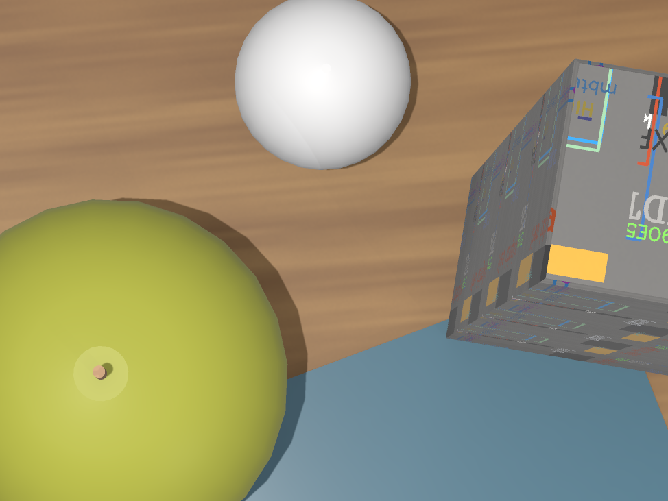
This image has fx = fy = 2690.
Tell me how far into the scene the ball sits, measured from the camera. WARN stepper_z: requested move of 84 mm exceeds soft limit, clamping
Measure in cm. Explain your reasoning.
Physical size ≈ 3.9 cm
Opposite edges: (260, 143), (384, 19)
Size in the image = √((384 - 260)² + (143 - 19)²) = 175 px
Depth = focal length · physical size / size in the image = 2690 · 3.9 / 175 = 59.9 cm
